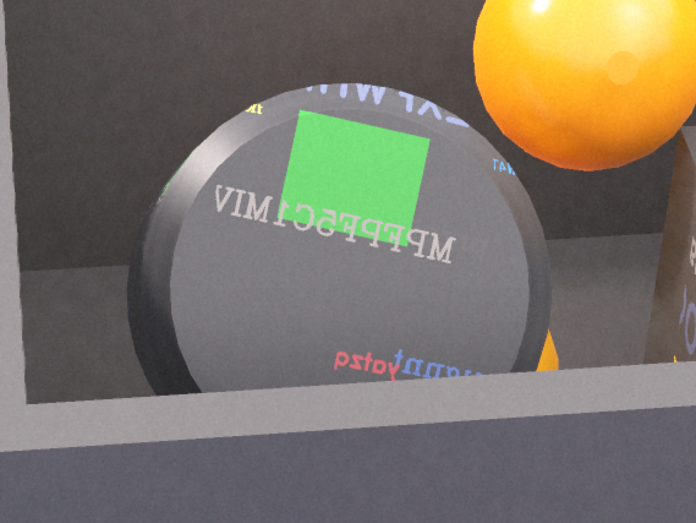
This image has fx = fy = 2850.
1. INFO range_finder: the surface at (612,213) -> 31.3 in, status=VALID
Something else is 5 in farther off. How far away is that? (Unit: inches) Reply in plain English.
Going by the figure you gave, it's 36.3 in.
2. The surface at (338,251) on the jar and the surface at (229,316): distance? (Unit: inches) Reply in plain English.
The straight-line distance between the surface at (338,251) on the jar and the surface at (229,316) is 1 in.
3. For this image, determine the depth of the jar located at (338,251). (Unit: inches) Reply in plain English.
The jar located at (338,251) is at a depth of 22.3 in.
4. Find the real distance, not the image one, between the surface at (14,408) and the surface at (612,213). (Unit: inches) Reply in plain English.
Going straight from the surface at (14,408) to the surface at (612,213) covers 13.5 in.
